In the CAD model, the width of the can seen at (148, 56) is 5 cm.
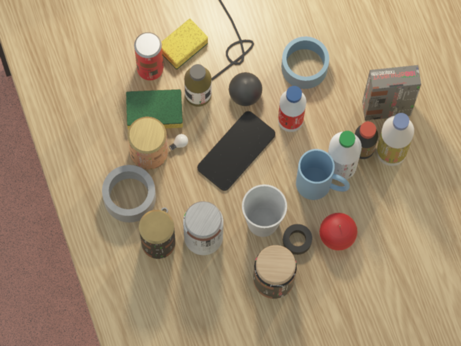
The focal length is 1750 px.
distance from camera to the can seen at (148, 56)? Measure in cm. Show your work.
True size ≈ 5.0 cm (from the question)
Endpoints: (135, 57), (162, 55)
Size in pixels = sqrt((162 - 135)^2 + (57 - 55)^2) = 27 px
Distance = focal length * true size / size in pixels = 1750 * 5.0 / 27 = 324.1 cm
